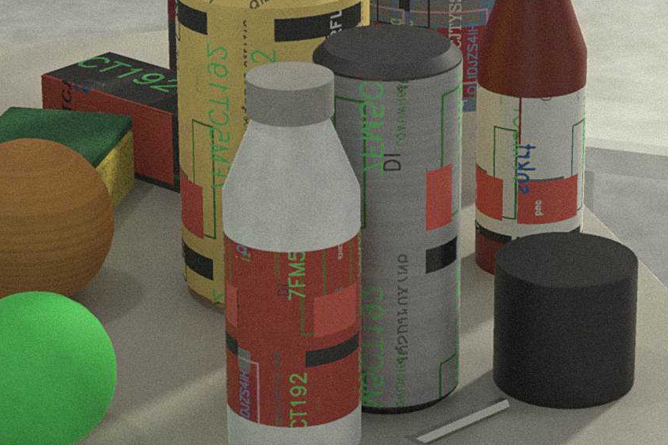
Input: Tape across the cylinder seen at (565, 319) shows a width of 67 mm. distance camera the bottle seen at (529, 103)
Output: 1332 mm
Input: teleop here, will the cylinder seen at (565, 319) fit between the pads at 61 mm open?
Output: Nope
